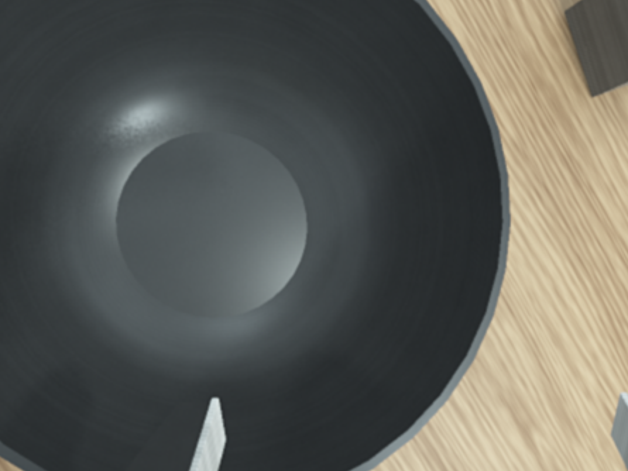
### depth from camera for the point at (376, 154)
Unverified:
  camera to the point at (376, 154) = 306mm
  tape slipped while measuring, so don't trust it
246mm

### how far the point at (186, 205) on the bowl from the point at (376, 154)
76mm

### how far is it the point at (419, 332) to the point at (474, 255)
34mm

